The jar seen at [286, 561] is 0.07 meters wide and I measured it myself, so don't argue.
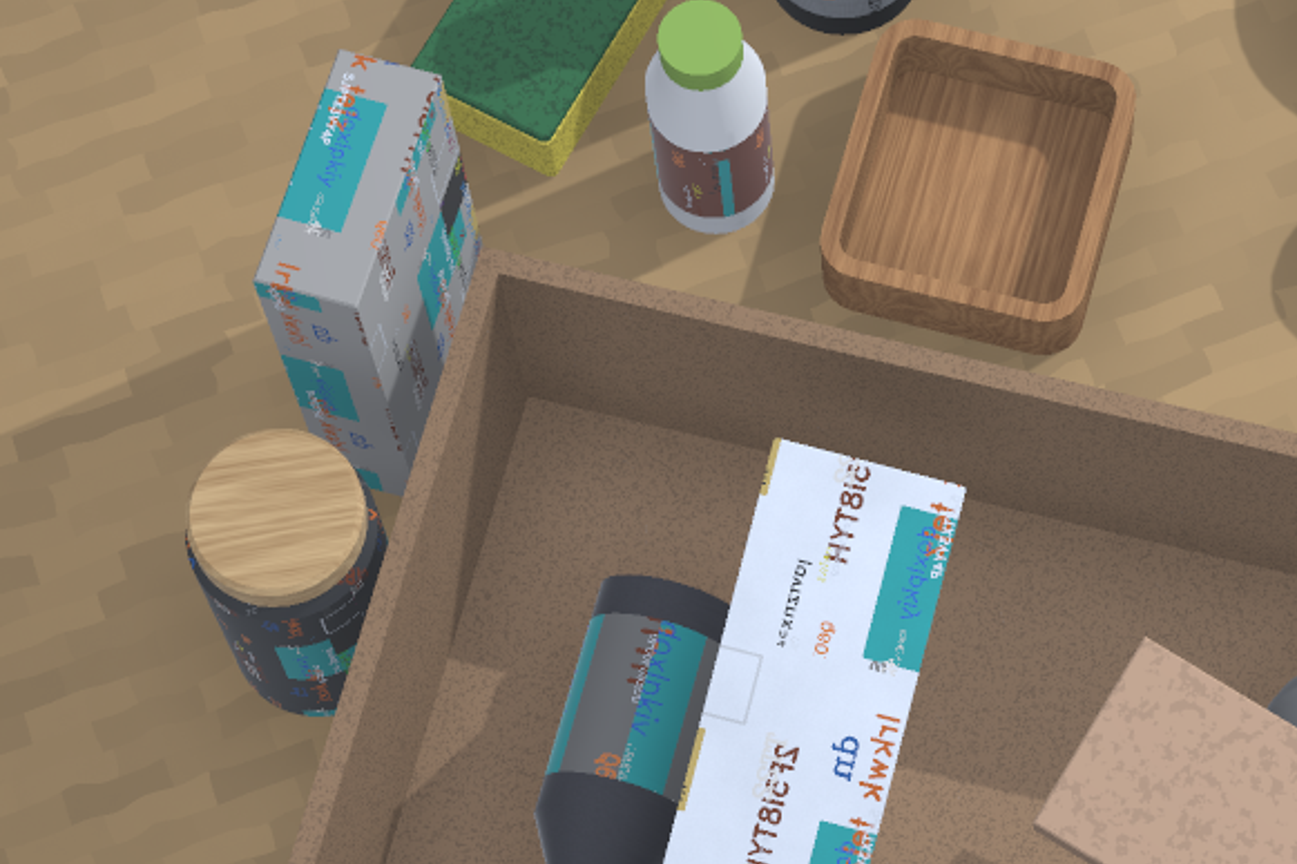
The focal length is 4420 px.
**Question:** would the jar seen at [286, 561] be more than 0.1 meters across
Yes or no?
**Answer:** no

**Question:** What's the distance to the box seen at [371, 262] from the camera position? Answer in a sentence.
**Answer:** Relative to the camera, the box seen at [371, 262] sits at a depth of 1.53 meters.

